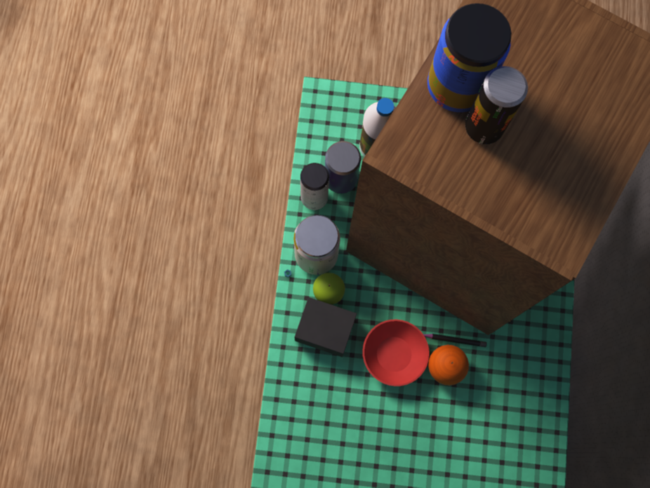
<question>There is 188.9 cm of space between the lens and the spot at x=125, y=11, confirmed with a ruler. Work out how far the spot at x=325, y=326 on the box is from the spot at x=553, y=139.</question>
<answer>43.9 cm</answer>
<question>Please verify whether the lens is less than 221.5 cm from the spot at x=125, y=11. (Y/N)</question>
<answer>Y</answer>
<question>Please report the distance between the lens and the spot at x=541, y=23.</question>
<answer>88.7 cm</answer>
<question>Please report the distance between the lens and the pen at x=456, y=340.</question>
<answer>119.3 cm</answer>
